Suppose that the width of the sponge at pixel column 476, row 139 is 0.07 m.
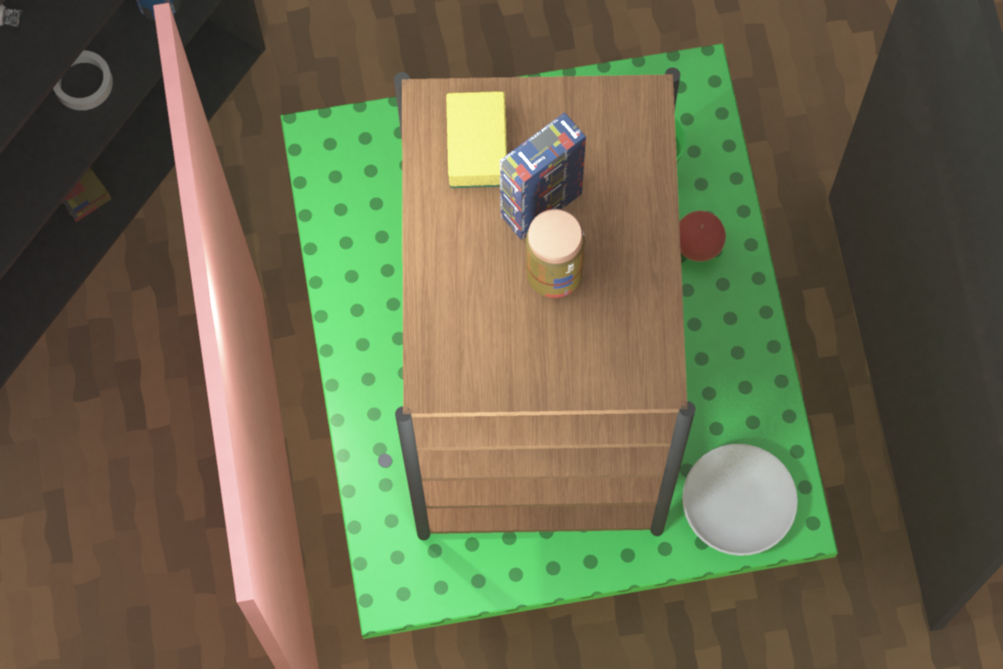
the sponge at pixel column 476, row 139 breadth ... 0.07 m
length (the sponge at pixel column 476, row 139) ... 0.12 m
